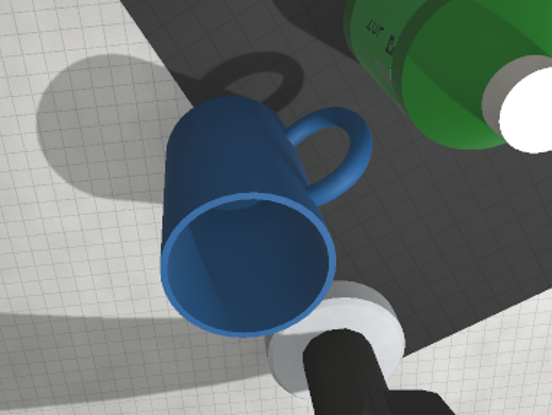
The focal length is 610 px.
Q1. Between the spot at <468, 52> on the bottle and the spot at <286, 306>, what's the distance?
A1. about 5.3 inches

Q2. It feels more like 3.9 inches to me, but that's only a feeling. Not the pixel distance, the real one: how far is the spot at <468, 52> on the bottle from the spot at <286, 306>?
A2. about 5.3 inches

